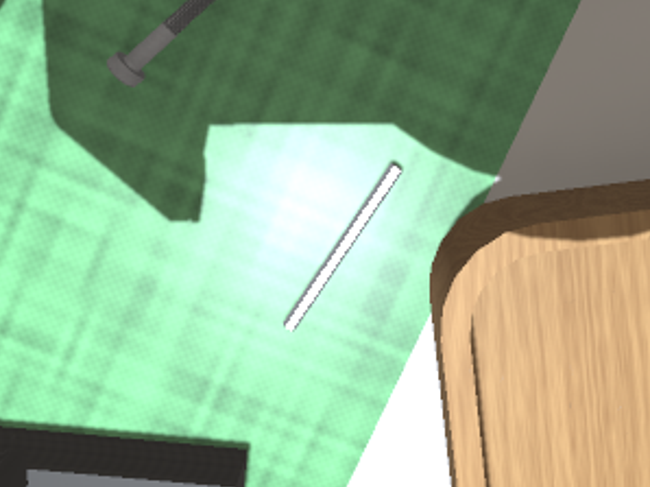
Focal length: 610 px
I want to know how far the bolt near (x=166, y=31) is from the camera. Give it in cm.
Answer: 12.6 cm
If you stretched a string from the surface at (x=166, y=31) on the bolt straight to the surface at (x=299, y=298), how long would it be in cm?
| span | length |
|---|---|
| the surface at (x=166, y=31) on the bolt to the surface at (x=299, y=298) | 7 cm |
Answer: 7 cm
